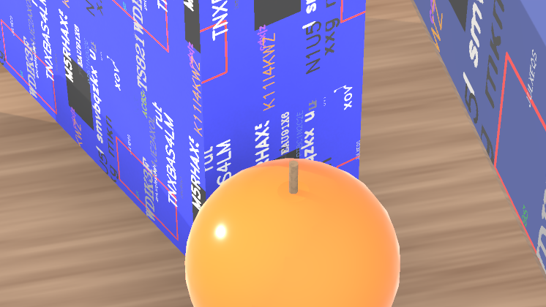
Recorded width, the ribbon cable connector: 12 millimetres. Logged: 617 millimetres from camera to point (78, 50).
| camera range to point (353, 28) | 573 millimetres |
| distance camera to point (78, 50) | 617 millimetres |
